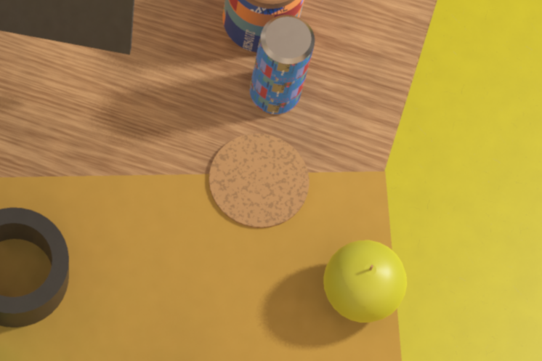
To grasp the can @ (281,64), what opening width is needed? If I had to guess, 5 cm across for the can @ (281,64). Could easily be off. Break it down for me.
Distance: about 188.6 cm
Edge pixels: (256, 57), (306, 71)
Size in pixels = sqrt((306 - 256)^2 + (71 - 57)^2) = 52 px
Focal length: about 1920 px
True size = distance * size in pixels / focal length = 188.6 * 52 / 1920 = 5.1 cm
